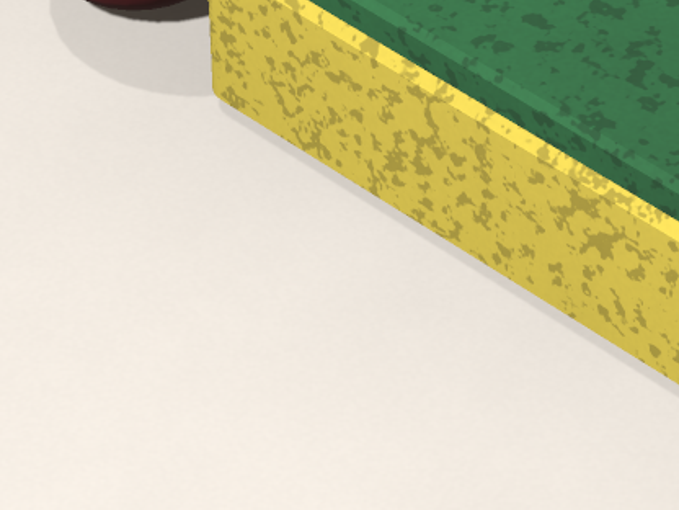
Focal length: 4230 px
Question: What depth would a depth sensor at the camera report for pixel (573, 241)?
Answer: 19.4 inches

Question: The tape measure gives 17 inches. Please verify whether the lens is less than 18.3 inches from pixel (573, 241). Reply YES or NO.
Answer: YES

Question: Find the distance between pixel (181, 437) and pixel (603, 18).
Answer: 2.4 inches

